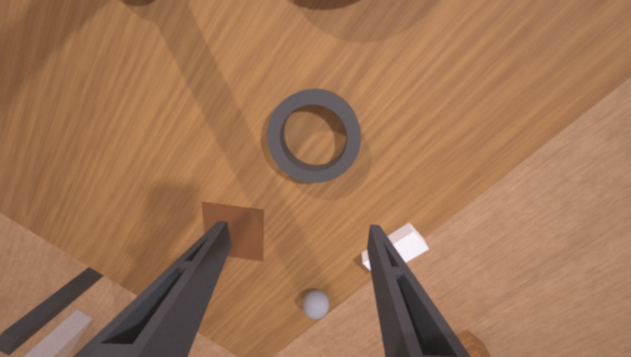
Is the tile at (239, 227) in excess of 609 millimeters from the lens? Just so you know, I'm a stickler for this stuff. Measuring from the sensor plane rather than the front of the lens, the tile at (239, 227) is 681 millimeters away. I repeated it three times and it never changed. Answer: yes
